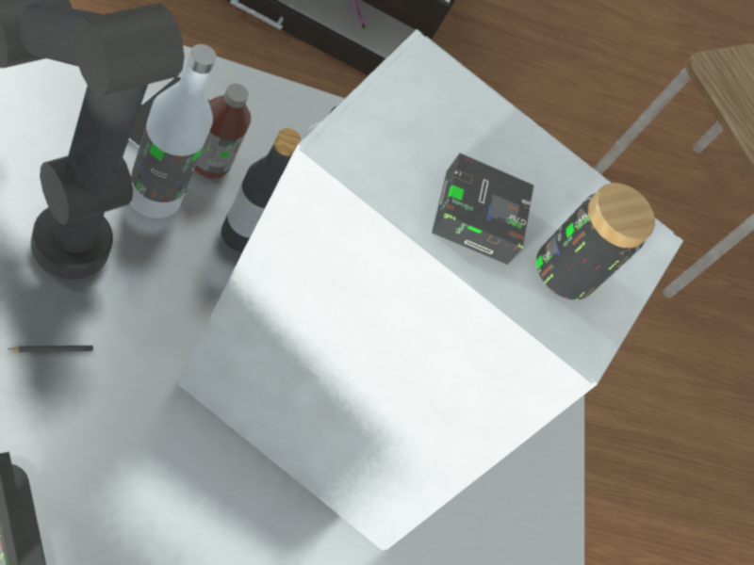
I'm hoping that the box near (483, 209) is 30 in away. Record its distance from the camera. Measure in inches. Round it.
about 39 in

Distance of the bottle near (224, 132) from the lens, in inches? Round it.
about 59 in

